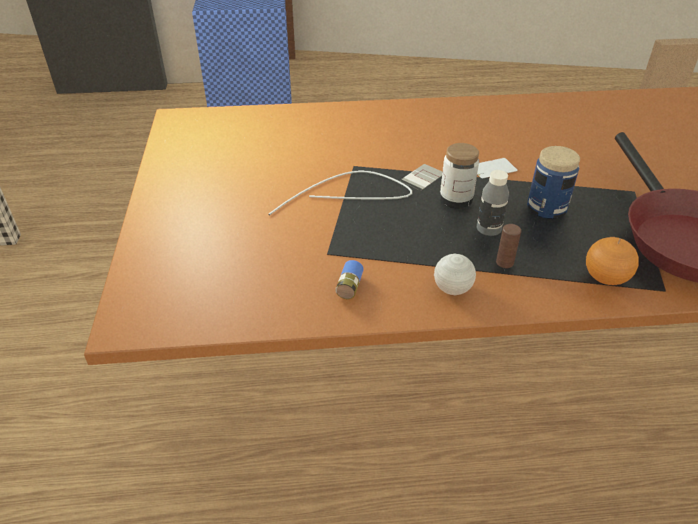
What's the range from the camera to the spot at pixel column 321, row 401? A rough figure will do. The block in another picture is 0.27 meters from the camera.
1.91 meters
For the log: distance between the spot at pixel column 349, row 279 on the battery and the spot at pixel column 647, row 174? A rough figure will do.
0.64 meters
